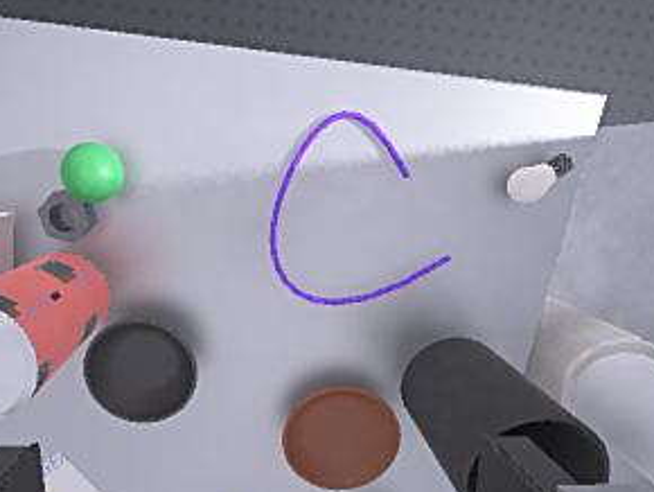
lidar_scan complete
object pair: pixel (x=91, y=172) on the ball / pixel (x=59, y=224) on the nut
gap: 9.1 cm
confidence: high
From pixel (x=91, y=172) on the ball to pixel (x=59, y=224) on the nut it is 9.1 cm.
